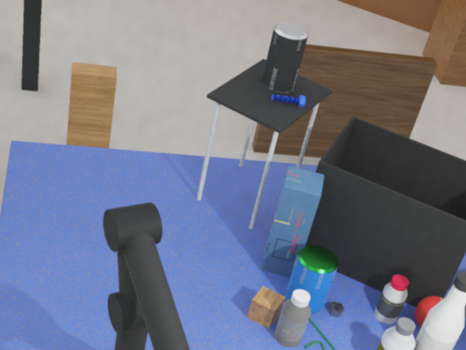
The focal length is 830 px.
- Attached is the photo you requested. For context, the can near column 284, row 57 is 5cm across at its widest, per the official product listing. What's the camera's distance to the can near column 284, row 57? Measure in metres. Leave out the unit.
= 1.21
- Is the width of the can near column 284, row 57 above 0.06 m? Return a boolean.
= false
